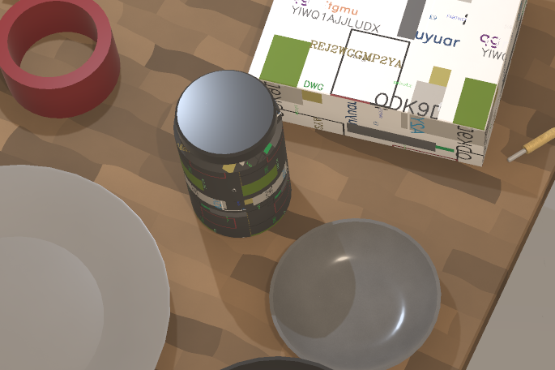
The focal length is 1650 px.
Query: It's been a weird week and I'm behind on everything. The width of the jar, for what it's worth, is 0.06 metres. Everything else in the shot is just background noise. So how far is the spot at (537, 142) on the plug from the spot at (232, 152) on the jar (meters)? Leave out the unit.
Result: 0.21
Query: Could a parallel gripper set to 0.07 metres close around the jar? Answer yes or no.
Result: Yes.
